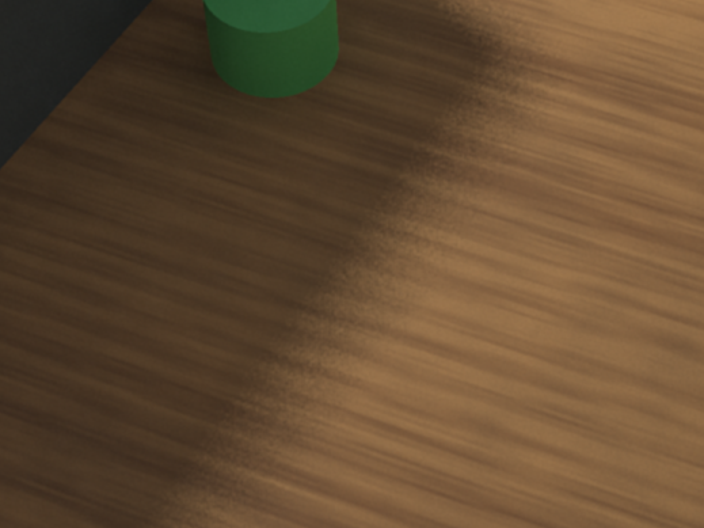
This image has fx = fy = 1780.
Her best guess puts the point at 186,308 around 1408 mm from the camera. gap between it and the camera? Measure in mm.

approximately 562 mm

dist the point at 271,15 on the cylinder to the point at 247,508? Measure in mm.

approximately 168 mm

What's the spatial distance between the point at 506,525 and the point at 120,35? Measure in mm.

approximately 231 mm

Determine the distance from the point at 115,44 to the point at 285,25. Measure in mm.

approximately 74 mm

